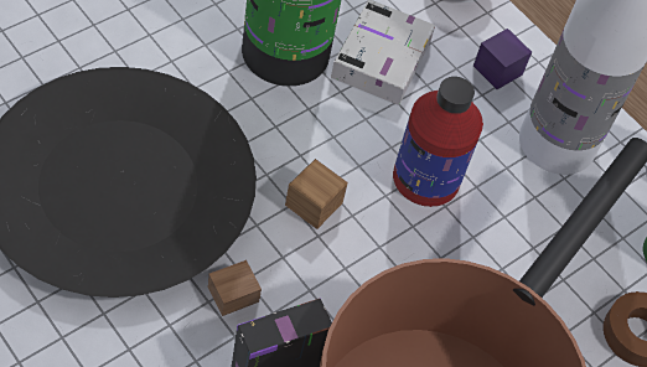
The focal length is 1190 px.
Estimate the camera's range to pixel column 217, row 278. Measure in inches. 39.3
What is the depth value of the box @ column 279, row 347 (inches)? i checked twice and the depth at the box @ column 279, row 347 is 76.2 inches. 76.2
